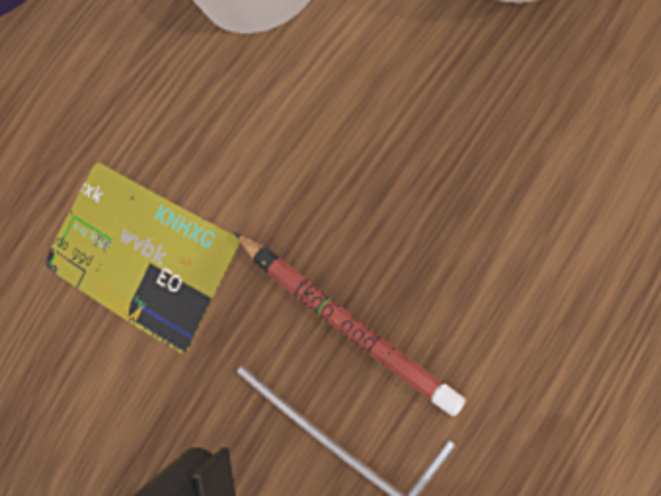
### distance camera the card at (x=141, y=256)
27.7cm

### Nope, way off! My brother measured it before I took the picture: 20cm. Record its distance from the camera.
20cm

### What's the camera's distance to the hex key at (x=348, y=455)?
17.3cm

